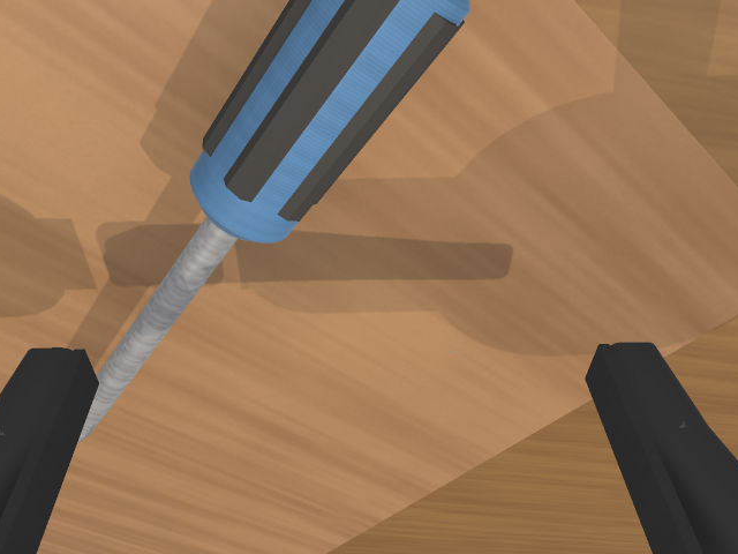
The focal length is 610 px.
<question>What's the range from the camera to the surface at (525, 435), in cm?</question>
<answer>18.4</answer>
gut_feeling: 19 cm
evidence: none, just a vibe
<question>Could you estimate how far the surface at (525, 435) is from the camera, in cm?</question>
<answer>18.4</answer>
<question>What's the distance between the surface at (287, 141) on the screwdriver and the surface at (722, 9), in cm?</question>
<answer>7.7</answer>
